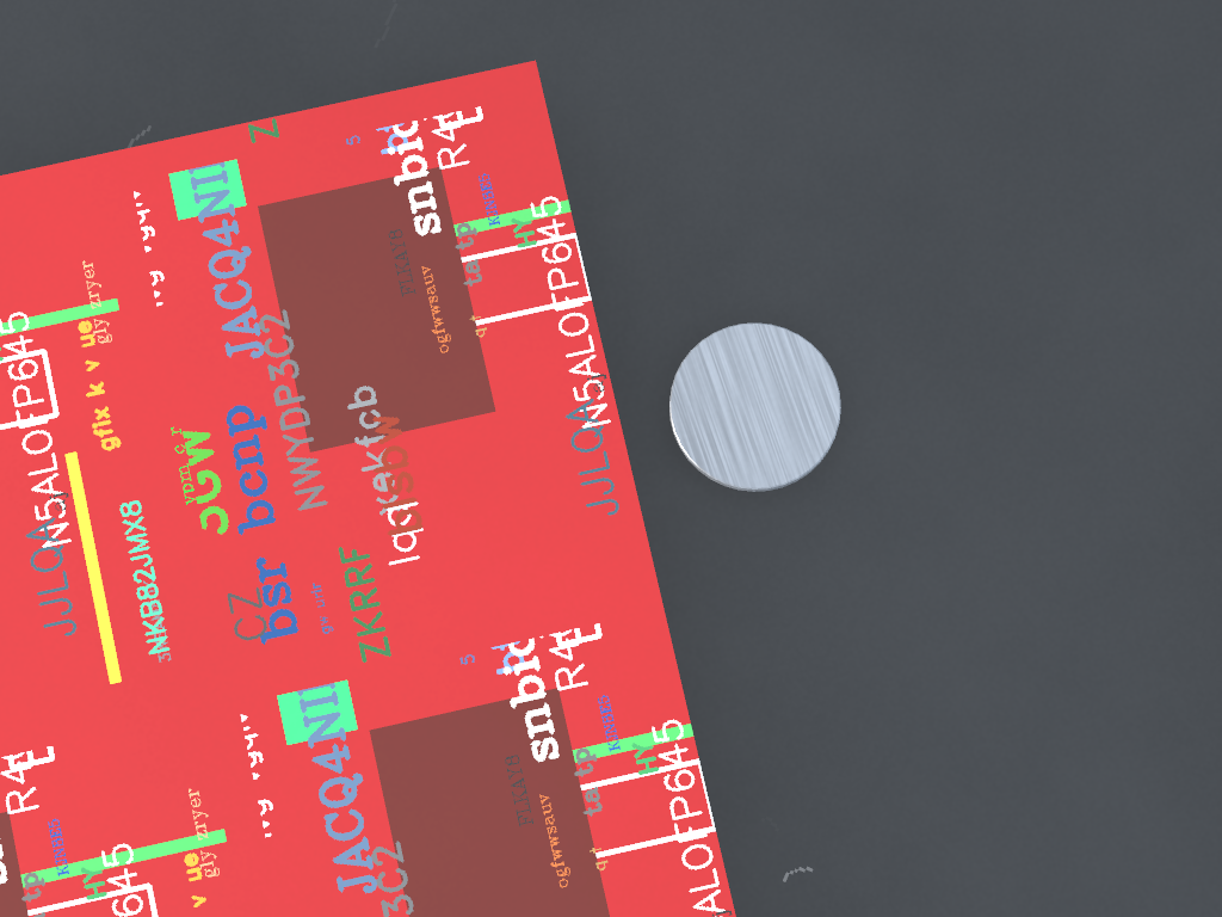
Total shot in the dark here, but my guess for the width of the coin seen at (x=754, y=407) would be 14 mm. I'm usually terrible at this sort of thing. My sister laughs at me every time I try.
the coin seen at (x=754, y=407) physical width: 26 mm
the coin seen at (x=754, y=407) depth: 514 mm
